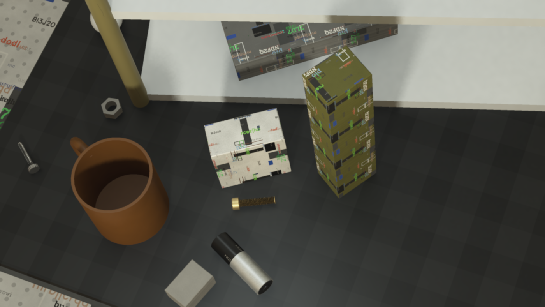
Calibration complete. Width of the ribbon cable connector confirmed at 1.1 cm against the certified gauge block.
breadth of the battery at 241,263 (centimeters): 2
